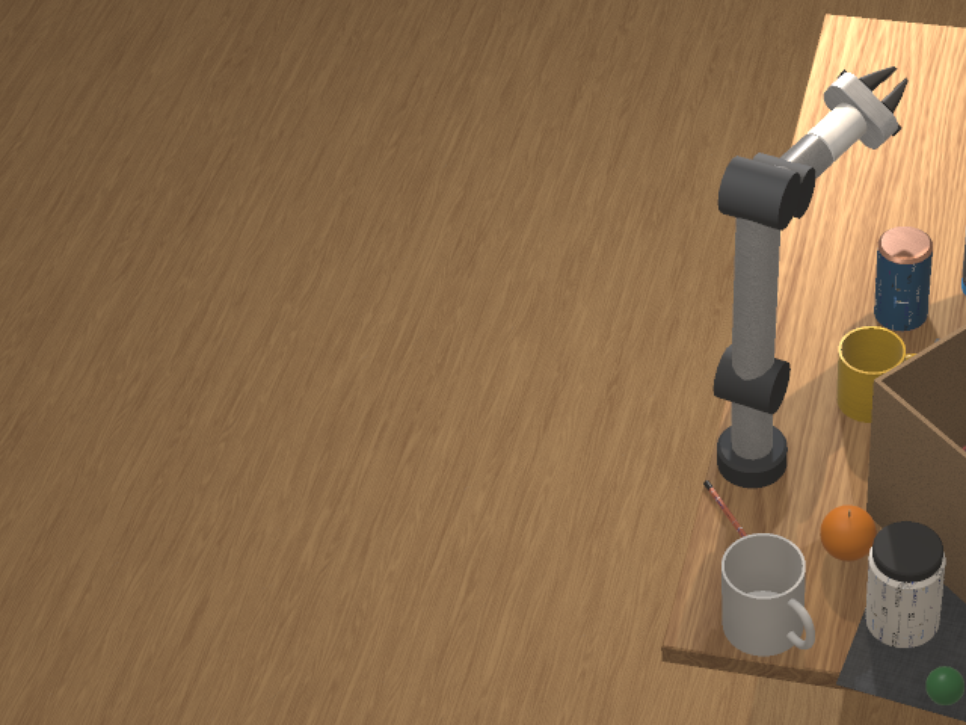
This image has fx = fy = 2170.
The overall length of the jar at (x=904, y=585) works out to 0.14 metres.
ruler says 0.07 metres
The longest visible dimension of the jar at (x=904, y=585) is 0.07 metres.
